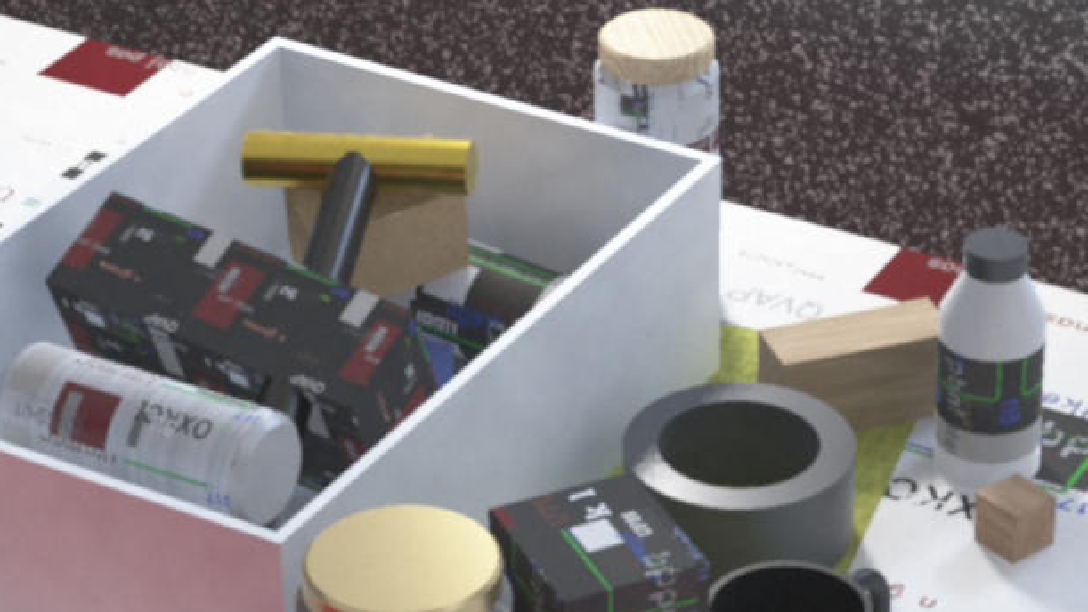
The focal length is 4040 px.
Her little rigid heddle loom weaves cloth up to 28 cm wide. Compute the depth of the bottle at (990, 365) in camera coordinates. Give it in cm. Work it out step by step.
Physical size ≈ 12.7 cm
Edges: (985, 487), (997, 227)
Apparent size = √((997 - 985)² + (487 - 227)²) = 260 px
Distance from the camera = focal length · physical size / apparent size = 4040 · 12.7 / 260 = 197.3 cm
